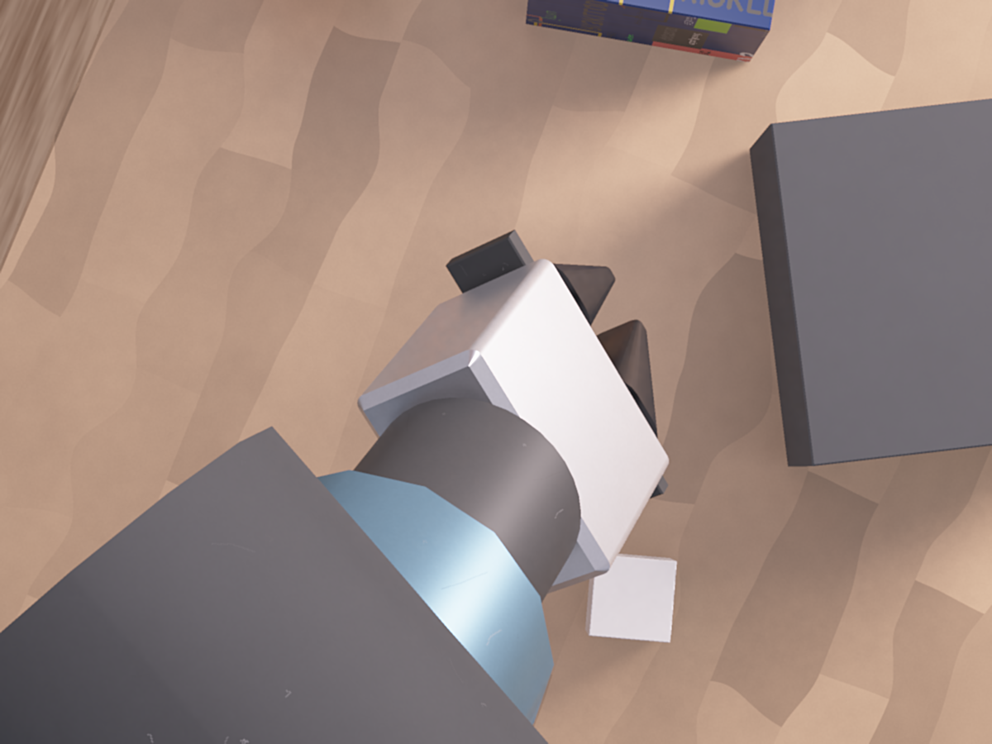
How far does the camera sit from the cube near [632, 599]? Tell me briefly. Approximately 95.1 cm.
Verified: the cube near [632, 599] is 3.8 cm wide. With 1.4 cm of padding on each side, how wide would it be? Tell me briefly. That would be 6.6 cm.
